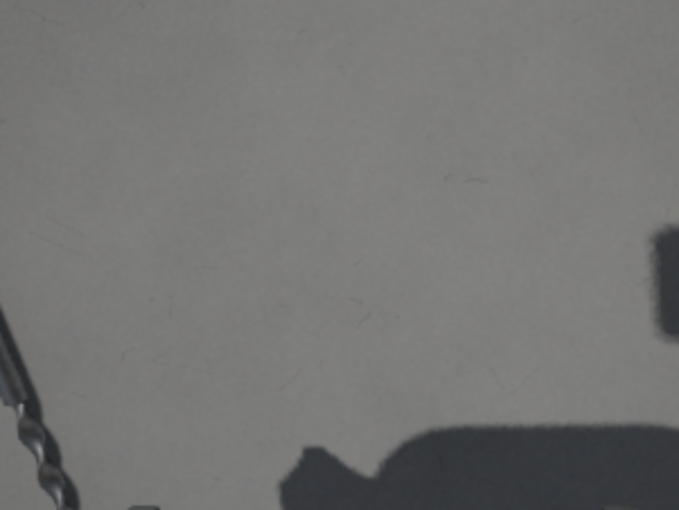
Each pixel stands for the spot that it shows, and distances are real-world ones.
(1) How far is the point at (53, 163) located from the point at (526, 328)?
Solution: Approximately 135 mm.
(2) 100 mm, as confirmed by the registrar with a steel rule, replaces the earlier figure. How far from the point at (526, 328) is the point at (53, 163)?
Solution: The answer is 100 mm.
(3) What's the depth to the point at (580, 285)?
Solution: The camera is 139 mm from the point at (580, 285).
